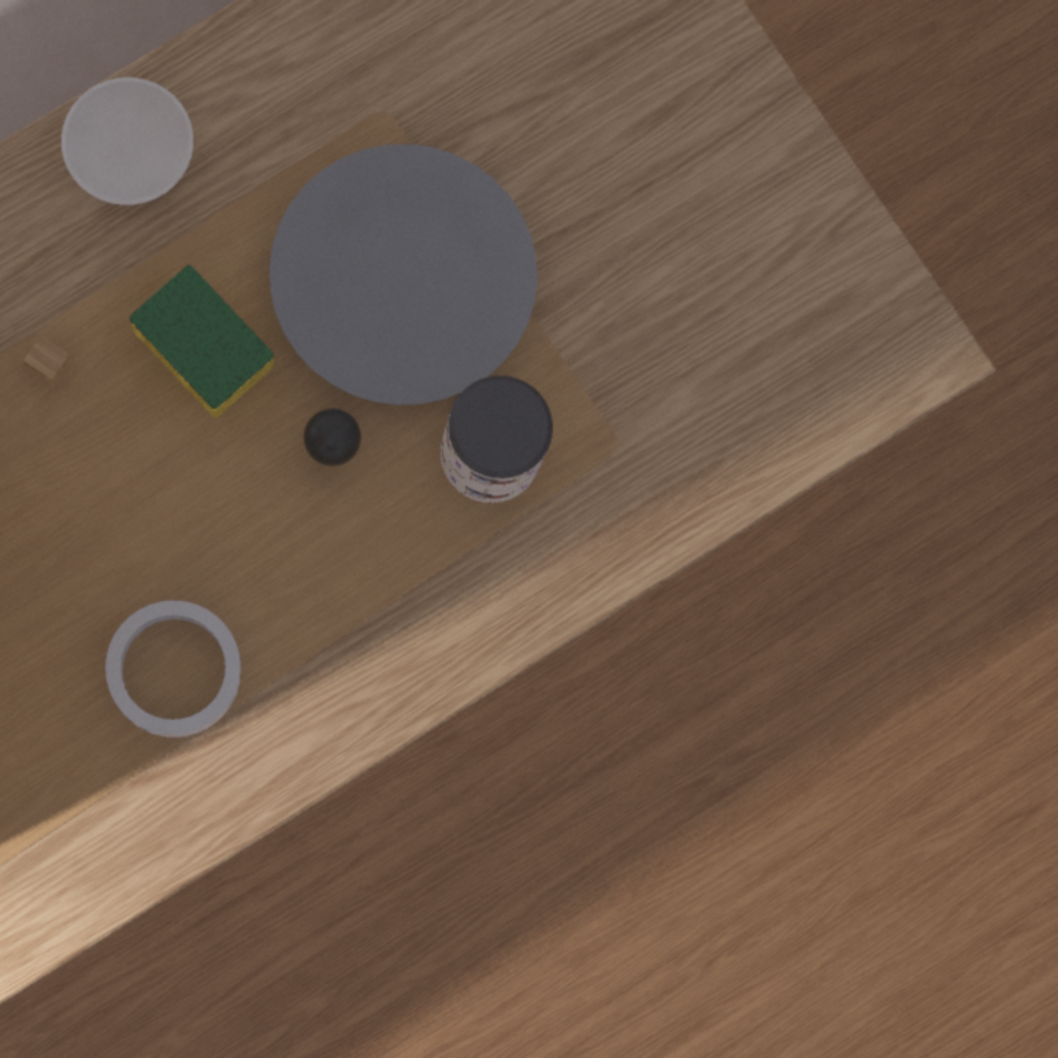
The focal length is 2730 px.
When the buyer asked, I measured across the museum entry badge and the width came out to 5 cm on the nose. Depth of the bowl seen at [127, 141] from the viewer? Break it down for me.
Real size ≈ 9.7 cm
Opposite edges: (62, 141), (192, 141)
Size in pixels = 192 - 62 = 130 px
Distance from the camera = focal length * real size / size in pixels = 2730 * 9.7 / 130 = 203.7 cm
